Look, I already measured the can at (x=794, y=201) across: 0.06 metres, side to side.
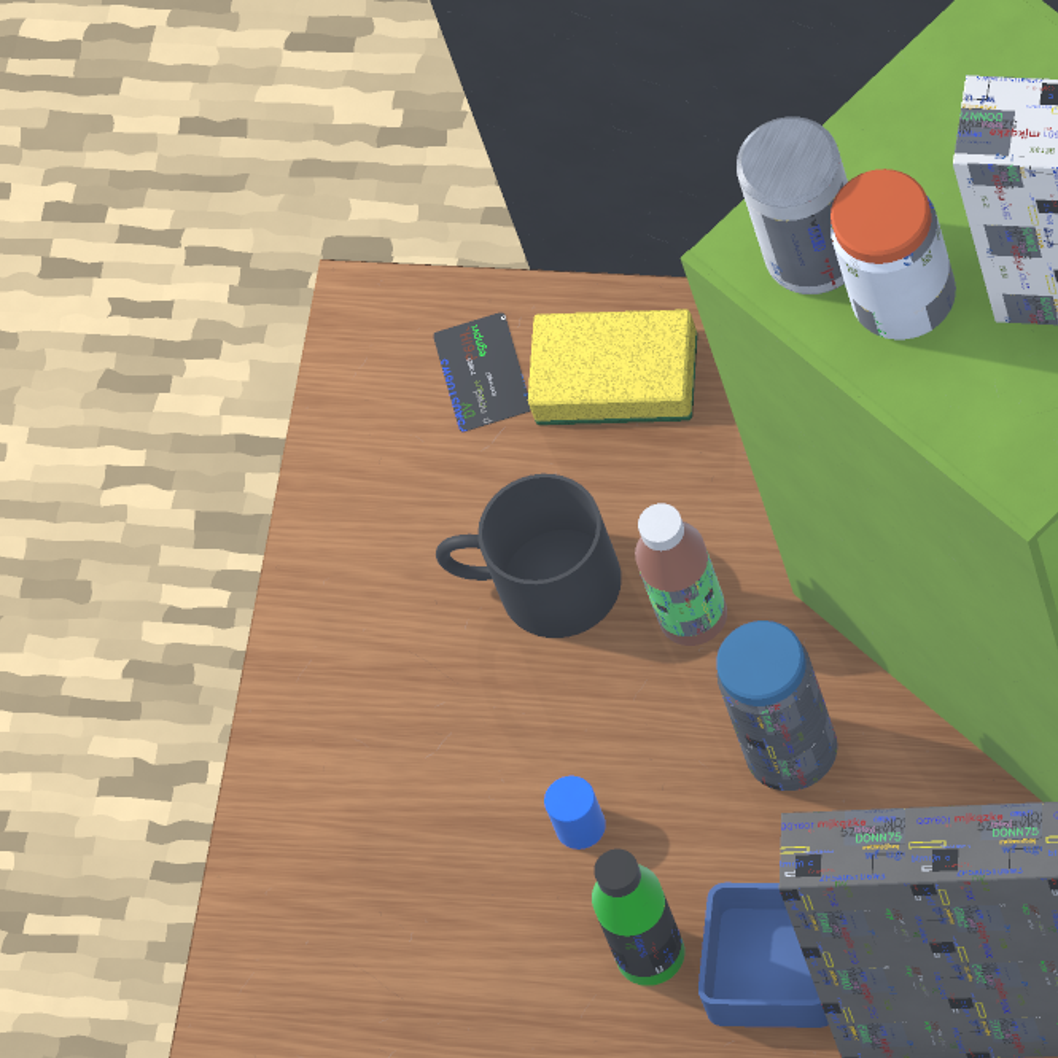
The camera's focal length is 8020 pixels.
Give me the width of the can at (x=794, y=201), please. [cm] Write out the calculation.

True size ≈ 6.0 cm (given)
So the width is 6.0 cm.
